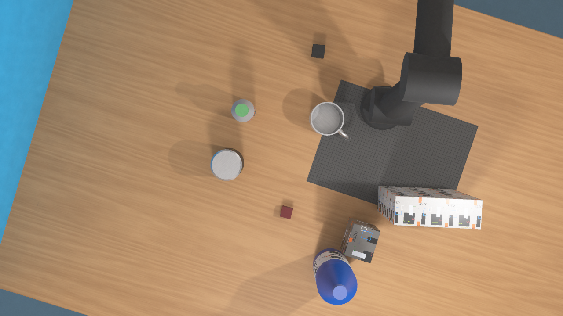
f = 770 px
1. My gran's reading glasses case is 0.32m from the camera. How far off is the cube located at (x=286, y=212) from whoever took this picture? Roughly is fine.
Somewhere near 1.9m.
